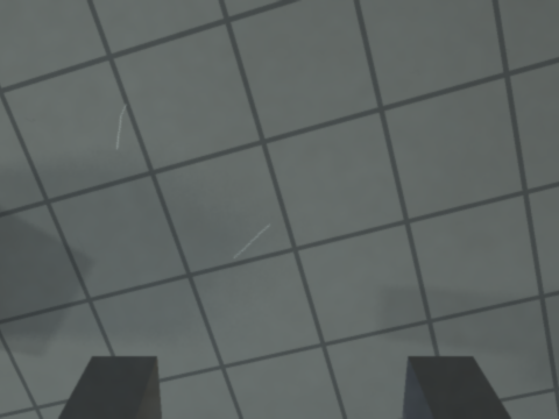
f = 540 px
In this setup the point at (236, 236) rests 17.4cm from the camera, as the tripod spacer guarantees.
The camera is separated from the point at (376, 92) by 15.8cm.
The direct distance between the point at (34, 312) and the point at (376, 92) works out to 13.6cm.
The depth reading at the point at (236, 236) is 17.4cm.
